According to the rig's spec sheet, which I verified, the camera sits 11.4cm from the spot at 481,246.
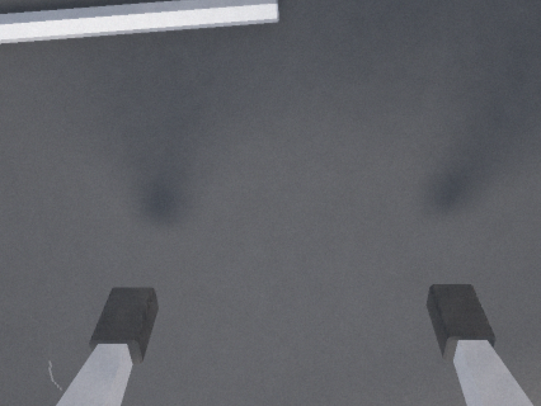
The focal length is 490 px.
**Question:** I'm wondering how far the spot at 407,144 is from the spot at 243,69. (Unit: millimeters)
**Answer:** 36 mm

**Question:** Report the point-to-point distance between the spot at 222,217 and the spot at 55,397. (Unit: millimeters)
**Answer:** 82 mm

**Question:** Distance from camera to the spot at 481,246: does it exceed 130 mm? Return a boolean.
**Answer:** false

